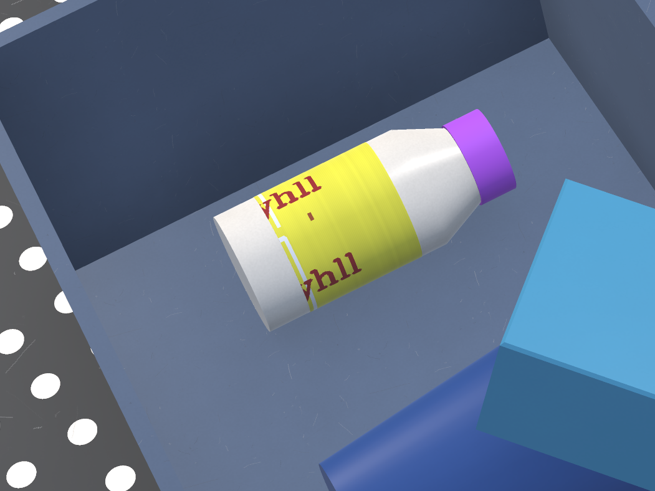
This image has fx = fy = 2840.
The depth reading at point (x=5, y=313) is 39.3 inches.
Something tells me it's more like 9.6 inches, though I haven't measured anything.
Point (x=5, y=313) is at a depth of 39.3 inches.
